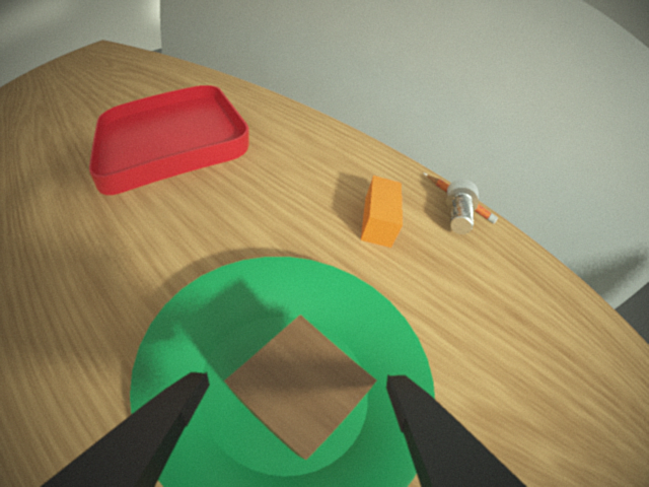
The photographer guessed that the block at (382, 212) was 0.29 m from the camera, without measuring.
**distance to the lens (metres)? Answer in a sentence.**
Along the camera's viewing axis, the block at (382, 212) is 0.204 m out.

